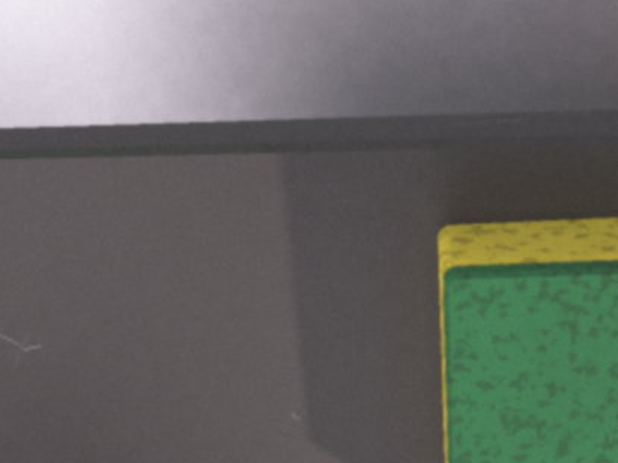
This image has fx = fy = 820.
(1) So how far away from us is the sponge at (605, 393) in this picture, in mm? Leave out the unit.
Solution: 167
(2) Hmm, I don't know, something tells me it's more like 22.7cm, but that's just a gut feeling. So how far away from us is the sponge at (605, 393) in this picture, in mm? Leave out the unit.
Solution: 167
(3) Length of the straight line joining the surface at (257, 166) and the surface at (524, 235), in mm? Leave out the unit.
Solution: 62
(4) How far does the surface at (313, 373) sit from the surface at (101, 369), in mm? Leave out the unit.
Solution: 57
